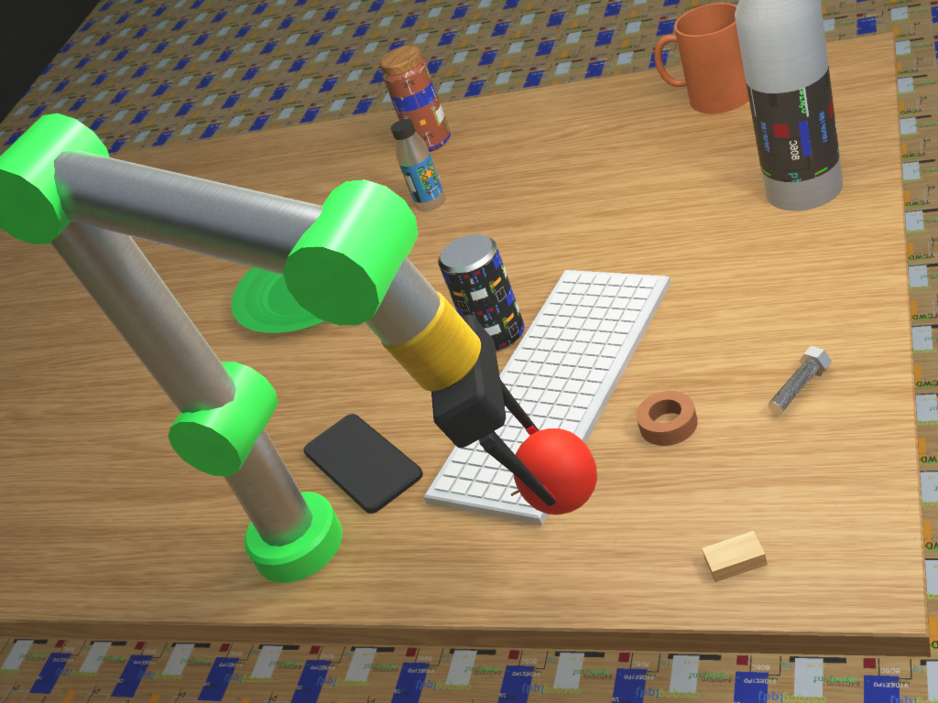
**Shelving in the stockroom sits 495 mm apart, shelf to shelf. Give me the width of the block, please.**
30 mm

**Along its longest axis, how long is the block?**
48 mm

